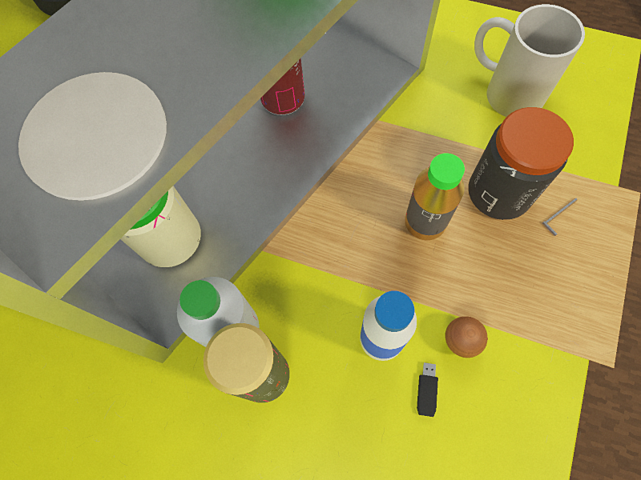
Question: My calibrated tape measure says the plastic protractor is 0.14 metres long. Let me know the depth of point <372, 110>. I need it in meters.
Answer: It's roughly 0.58 metres from the lens.

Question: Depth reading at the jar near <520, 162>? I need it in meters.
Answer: 0.437 metres.

